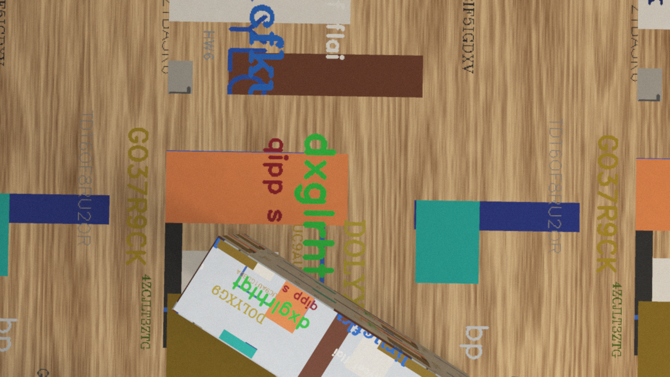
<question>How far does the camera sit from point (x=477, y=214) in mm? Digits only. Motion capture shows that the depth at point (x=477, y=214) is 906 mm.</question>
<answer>906</answer>
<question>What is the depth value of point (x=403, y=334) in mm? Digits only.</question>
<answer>893</answer>
